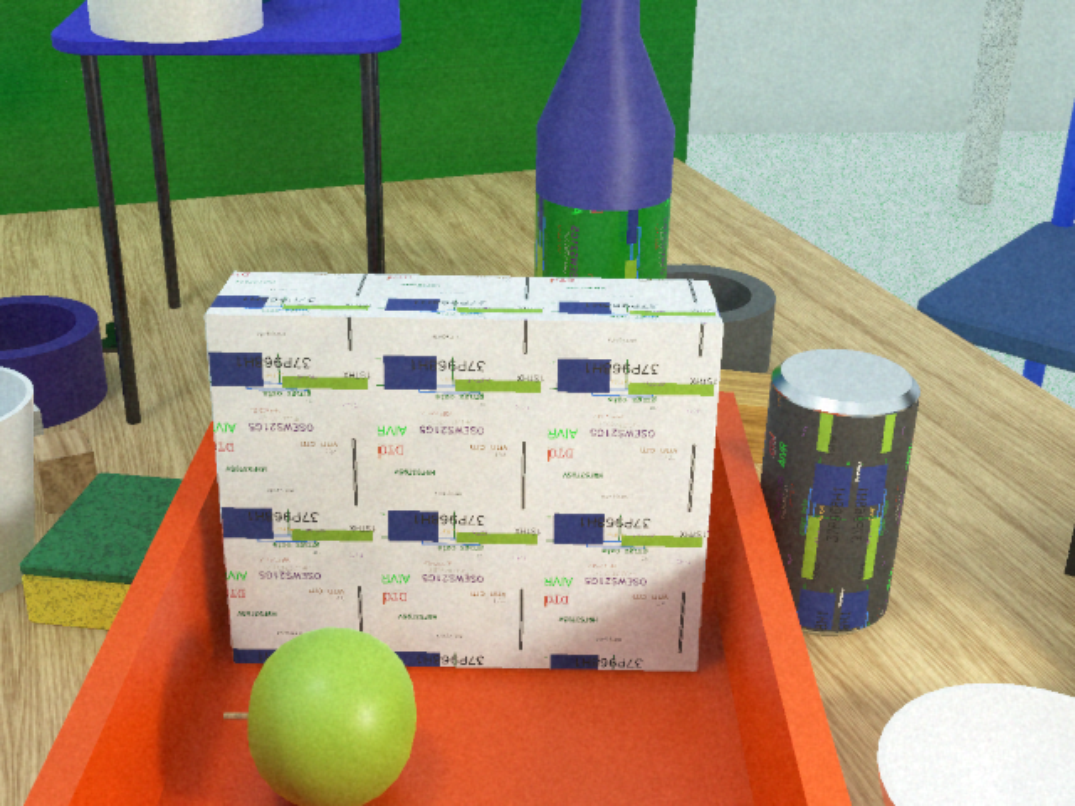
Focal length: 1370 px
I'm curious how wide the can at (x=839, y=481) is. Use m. Around 0.064 m.
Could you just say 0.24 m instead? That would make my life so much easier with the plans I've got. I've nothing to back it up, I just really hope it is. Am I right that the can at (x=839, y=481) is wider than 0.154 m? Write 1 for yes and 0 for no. 0
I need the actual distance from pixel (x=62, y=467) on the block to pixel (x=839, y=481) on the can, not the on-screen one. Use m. Around 0.402 m.
